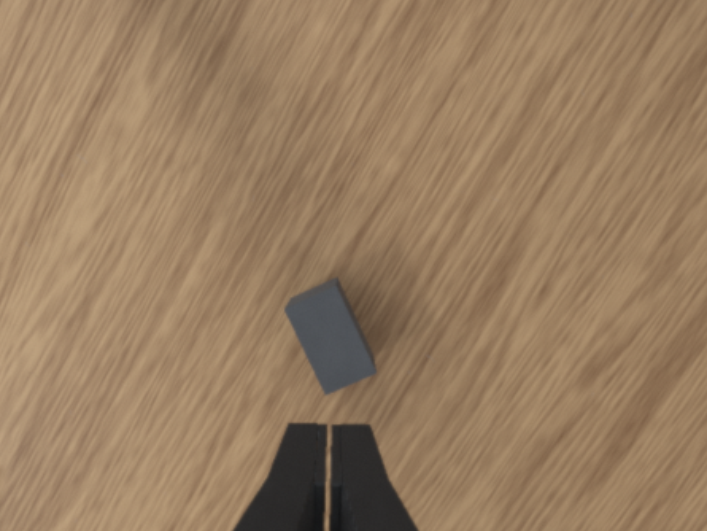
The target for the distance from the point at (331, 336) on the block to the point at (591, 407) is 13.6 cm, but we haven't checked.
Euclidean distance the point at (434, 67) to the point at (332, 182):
7.8 cm
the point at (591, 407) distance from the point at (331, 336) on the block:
15.6 cm
